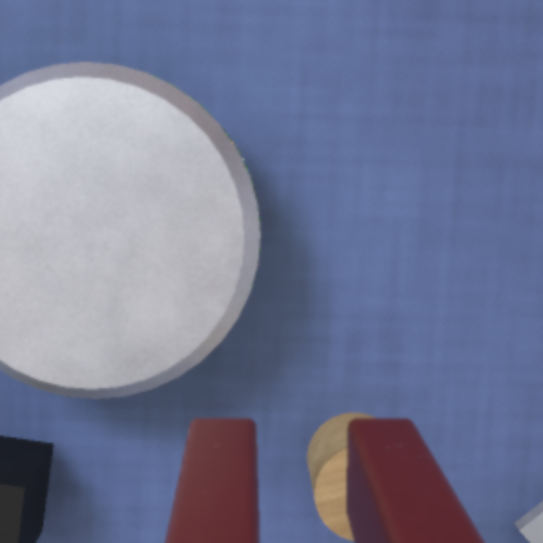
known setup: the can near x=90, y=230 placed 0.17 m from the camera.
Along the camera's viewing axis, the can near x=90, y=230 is 0.17 m out.
